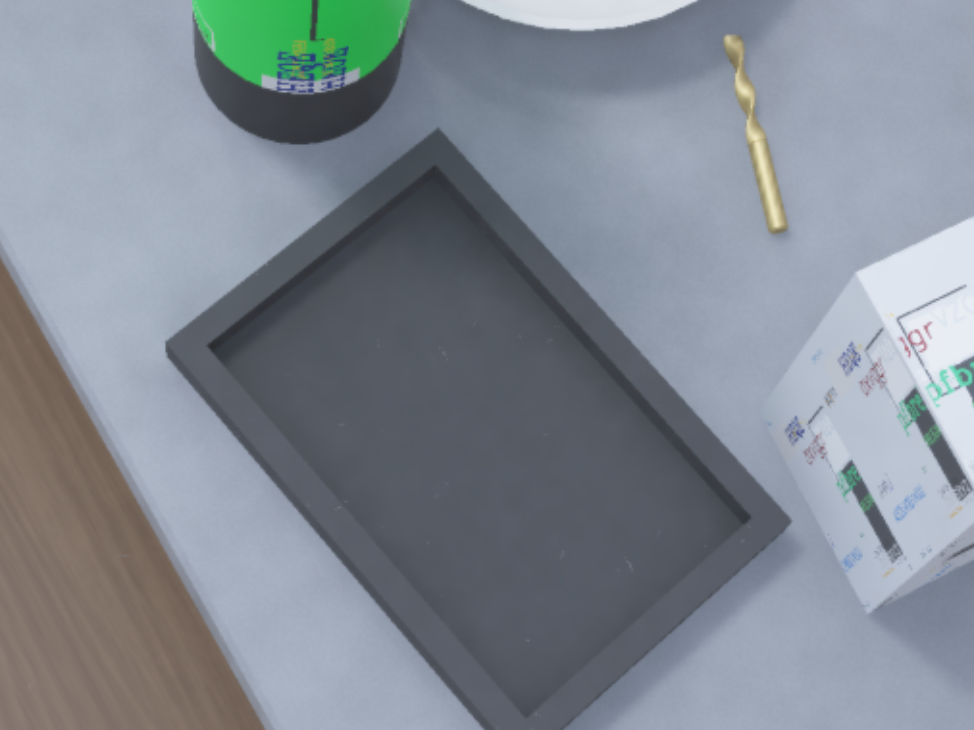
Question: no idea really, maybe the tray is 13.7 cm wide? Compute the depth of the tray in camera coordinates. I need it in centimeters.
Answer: 73.5 cm.

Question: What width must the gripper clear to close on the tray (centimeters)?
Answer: 9.9 cm.

